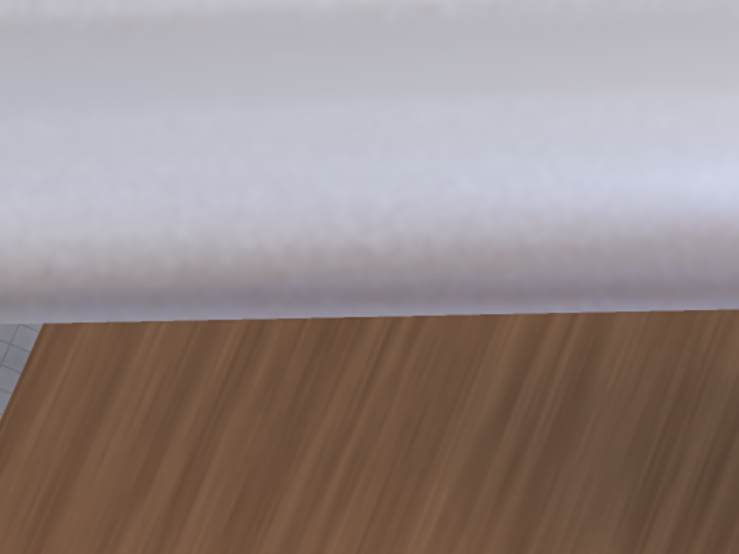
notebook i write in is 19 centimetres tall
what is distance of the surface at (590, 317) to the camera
Depth: 87.9 centimetres.
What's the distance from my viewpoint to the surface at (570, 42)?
Roughly 37.7 centimetres.
